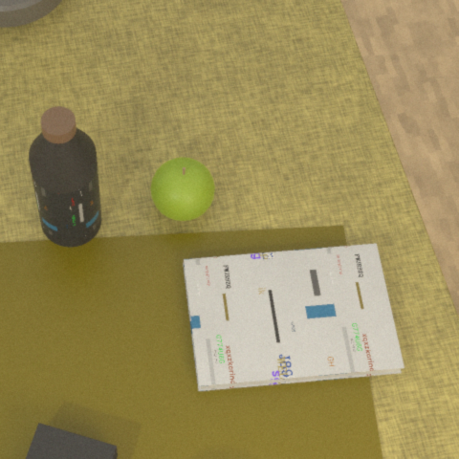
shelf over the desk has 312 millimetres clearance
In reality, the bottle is 60 millimetres wide.
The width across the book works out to 131 millimetres.
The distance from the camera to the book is 967 millimetres.
